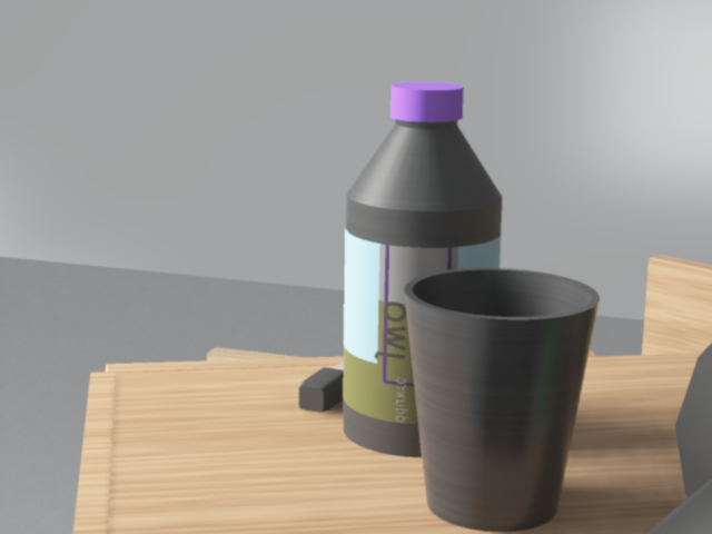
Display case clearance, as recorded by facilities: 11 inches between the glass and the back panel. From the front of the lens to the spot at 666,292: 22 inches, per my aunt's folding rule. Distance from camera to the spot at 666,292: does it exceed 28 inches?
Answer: nope
